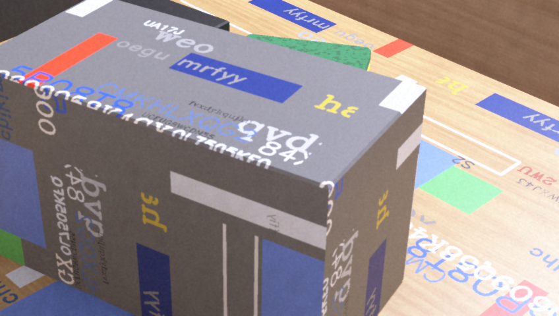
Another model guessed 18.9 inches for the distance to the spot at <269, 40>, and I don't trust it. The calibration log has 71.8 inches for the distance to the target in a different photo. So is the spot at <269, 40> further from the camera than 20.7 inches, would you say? No
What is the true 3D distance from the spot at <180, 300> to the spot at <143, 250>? 0.8 inches
